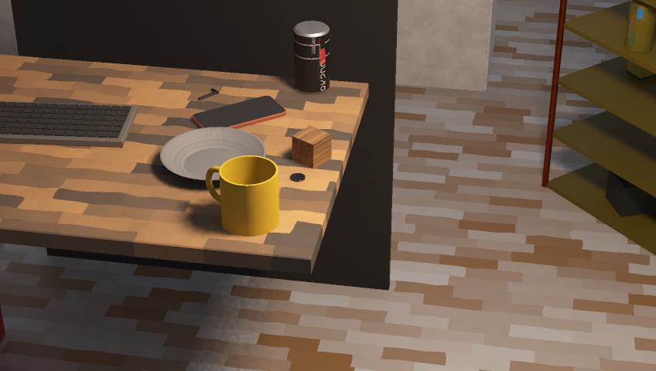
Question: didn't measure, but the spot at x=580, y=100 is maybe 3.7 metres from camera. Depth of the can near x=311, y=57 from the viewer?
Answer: 2.3 metres.

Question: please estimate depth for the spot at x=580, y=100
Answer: 3.86 metres.

